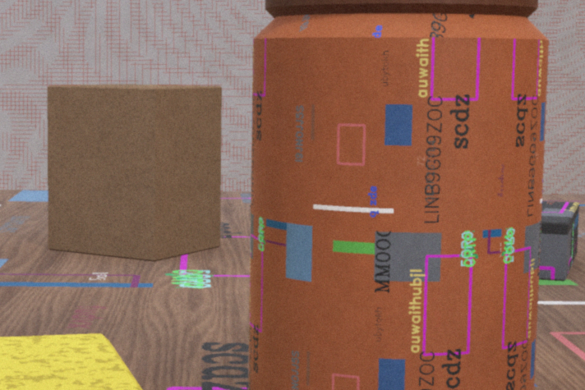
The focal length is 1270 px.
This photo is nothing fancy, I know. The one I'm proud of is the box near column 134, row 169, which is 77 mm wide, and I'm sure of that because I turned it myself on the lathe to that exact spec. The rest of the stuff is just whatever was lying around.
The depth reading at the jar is 220 mm.
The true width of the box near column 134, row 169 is 77 mm.
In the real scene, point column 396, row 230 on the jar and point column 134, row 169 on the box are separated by 324 mm, point to point.
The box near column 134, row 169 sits 538 mm from the camera.
